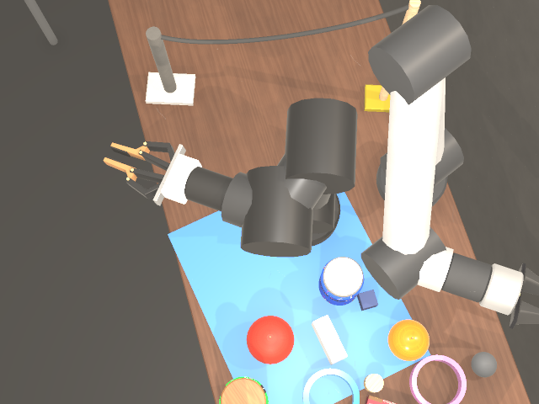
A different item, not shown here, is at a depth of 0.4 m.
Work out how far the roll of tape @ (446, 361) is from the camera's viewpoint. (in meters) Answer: about 1.29 m
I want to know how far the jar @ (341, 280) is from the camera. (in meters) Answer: about 1.26 m
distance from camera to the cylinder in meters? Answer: about 1.28 m
